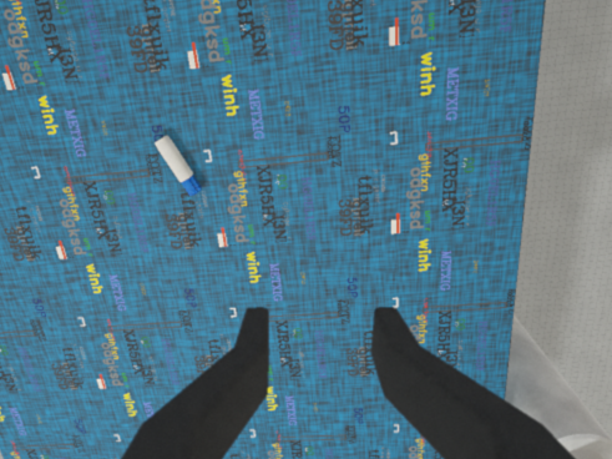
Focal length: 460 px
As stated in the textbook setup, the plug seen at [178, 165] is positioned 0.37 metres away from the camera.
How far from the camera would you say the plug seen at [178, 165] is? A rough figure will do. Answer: 0.37 metres
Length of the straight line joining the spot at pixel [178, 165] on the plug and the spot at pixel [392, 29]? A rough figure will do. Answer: 0.19 metres
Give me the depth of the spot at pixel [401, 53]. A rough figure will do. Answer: 0.35 metres
